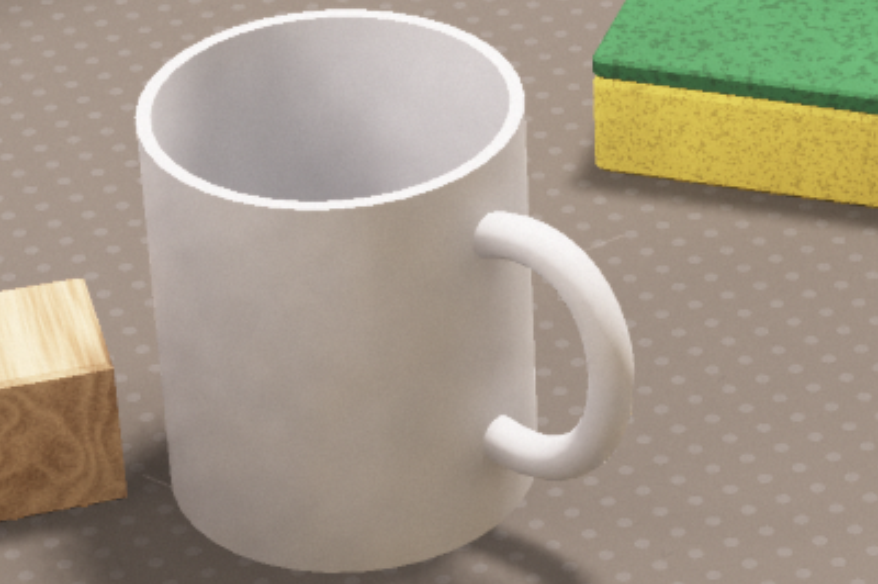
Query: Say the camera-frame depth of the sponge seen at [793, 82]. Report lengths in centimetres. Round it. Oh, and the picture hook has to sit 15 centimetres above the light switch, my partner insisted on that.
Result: 104 centimetres.
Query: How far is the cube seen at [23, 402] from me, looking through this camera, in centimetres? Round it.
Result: 92 centimetres.
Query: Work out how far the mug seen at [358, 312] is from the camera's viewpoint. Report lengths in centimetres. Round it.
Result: 89 centimetres.
